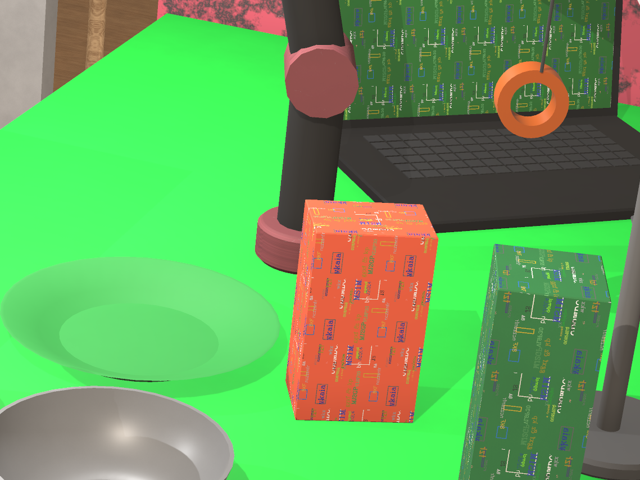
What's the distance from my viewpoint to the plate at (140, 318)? 1.63 m
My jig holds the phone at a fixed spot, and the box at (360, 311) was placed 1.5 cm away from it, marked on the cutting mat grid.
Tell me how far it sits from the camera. About 1.48 m, going by the photo. Is 1.5 cm a typo?
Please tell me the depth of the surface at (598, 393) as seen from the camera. 1.57 m
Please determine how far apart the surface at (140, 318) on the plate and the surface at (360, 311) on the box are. 0.23 m
